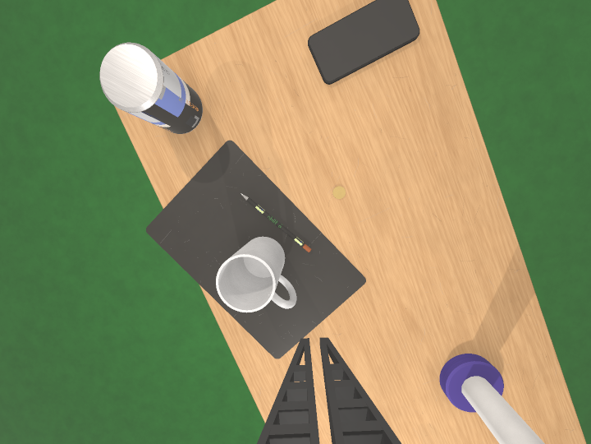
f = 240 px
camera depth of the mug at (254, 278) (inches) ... 15
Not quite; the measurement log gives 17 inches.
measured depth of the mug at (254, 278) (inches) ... 17
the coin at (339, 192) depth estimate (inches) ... 17
